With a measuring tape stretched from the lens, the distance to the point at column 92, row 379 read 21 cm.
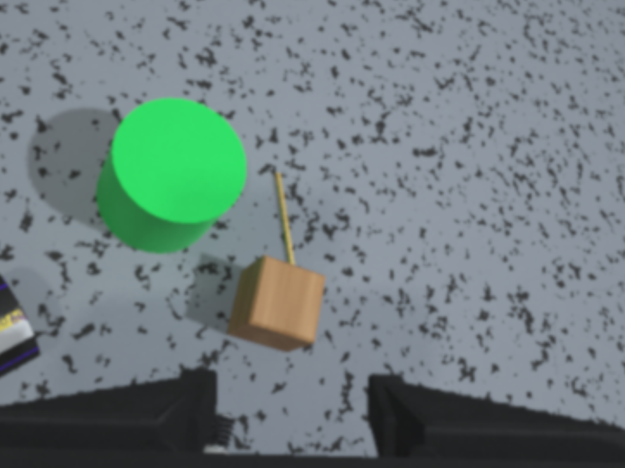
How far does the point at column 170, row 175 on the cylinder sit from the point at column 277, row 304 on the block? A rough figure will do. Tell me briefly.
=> 6 cm
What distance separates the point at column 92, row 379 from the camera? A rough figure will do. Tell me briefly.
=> 21 cm.
